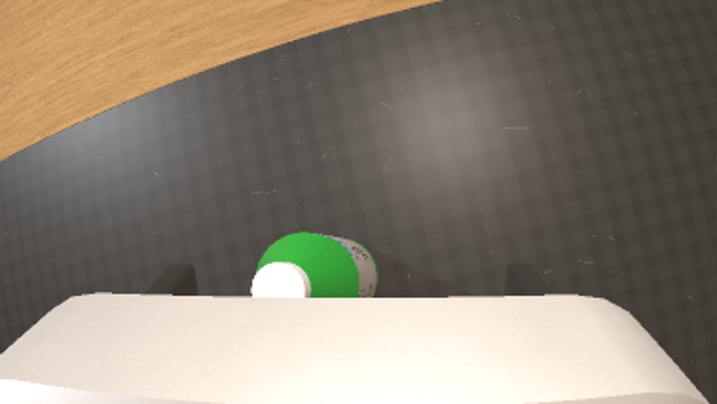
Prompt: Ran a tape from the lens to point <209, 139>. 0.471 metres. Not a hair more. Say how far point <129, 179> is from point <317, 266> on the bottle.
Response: 0.287 metres.

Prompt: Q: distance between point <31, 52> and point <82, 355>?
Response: 1.638 metres.

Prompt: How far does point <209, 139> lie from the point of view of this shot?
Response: 0.471 metres.

